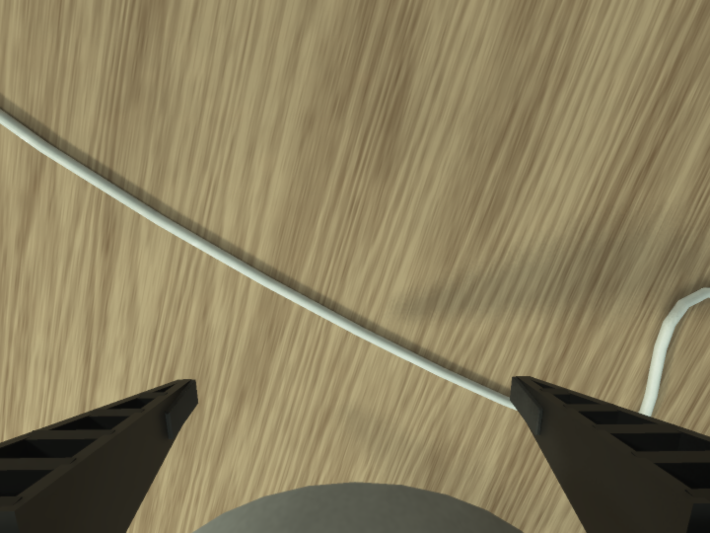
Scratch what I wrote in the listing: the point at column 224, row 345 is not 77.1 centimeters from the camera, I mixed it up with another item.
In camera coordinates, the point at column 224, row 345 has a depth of 15.4 centimeters.
